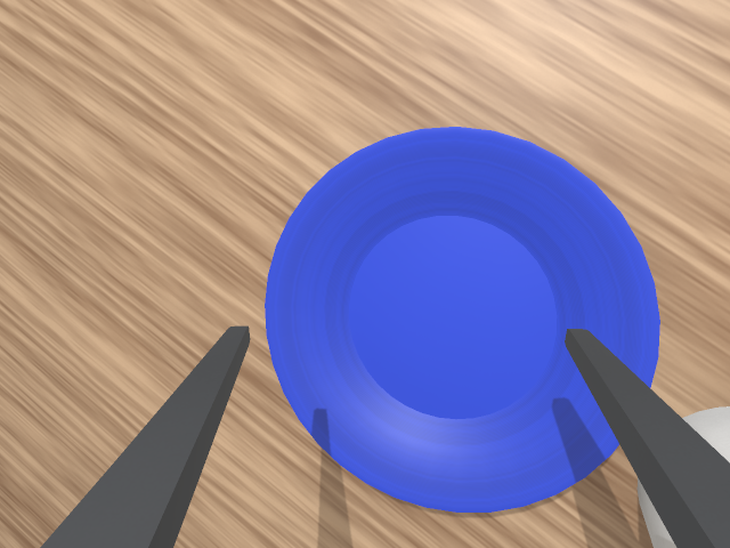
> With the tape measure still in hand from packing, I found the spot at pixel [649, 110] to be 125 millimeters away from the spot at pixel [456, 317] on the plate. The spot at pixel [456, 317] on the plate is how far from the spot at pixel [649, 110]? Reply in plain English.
As the crow flies, the spot at pixel [456, 317] on the plate to the spot at pixel [649, 110] is 125 millimeters.
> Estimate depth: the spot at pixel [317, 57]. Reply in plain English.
The camera is separated from the spot at pixel [317, 57] by 273 millimeters.
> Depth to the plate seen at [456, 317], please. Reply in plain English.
The depth at the plate seen at [456, 317] is 266 millimeters.
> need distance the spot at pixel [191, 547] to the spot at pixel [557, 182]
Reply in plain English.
Straight-line distance, the spot at pixel [191, 547] to the spot at pixel [557, 182]: 312 millimeters.
